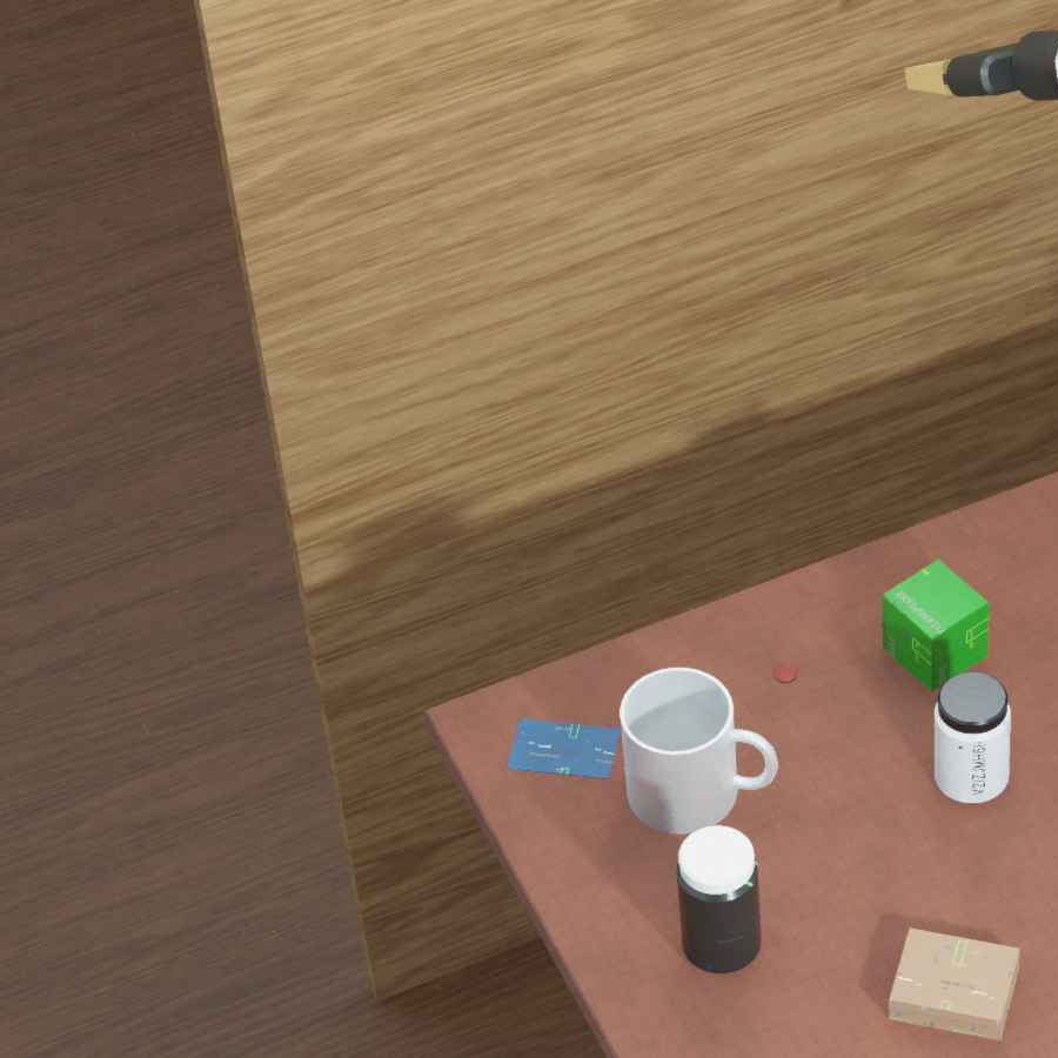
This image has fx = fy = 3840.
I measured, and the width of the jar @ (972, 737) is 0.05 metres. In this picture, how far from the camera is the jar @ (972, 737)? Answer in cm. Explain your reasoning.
Real size = 5.0 cm (as stated)
Opposite edges: (935, 737), (1009, 737)
Size in pixels = 1009 − 935 = 74 px
Depth = focal length × real size / size in pixels = 3840 × 5.0 / 74 = 259.5 cm
